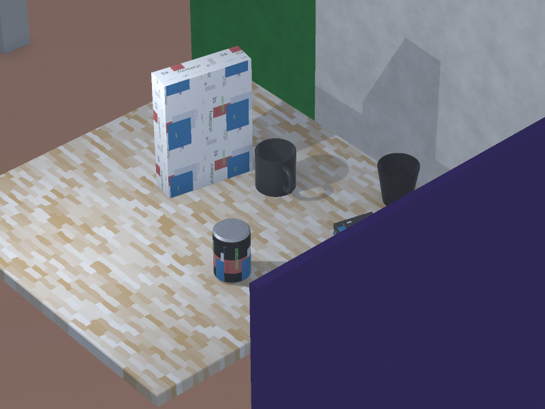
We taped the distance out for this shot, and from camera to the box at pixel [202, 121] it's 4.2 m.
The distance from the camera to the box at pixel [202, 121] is 4.2 m.
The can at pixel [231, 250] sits 4 m from the camera.
